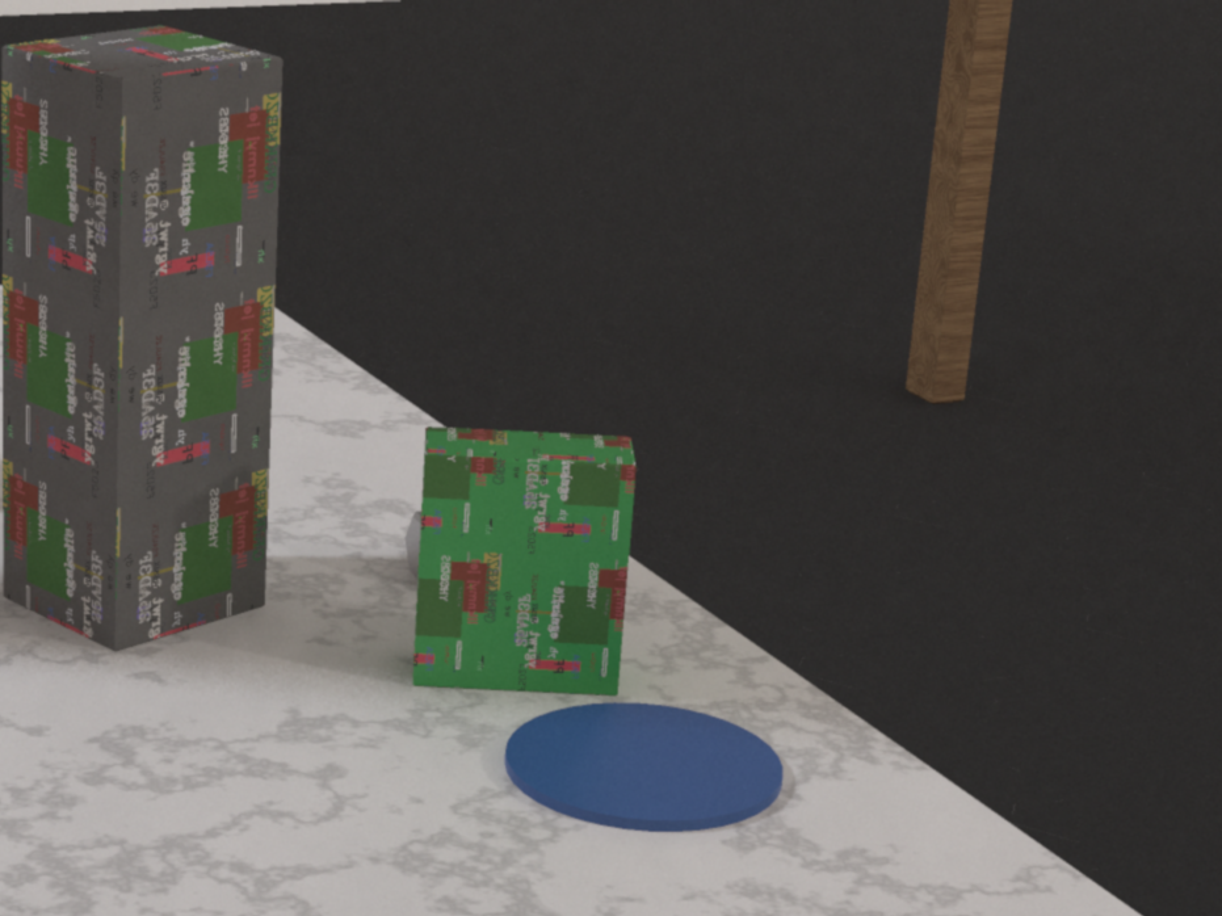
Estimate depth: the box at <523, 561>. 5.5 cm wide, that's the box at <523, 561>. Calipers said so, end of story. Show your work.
True span = 5.5 cm (from the question)
Endpoints: (418, 556), (627, 566)
Span in pixels = √((627 - 418)² + (566 - 556)²) = 209 px
Focal length ≈ 2950 px
Distance from the camera = focal length · true span / span in pixels = 2950 · 5.5 / 209 = 77.6 cm
